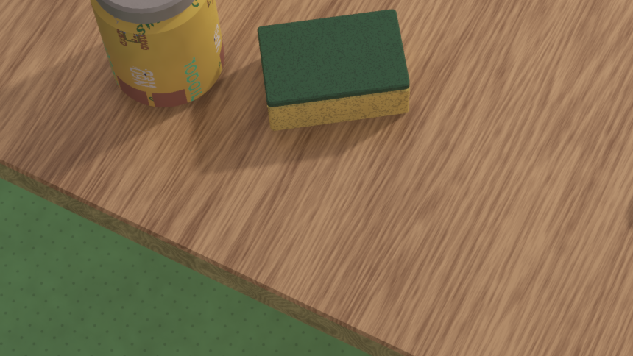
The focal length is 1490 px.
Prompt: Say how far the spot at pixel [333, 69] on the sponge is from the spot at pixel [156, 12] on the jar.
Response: 4.9 inches.

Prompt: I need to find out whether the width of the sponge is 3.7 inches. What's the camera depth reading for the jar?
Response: 34.6 inches.

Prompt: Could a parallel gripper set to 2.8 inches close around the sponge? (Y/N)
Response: N.

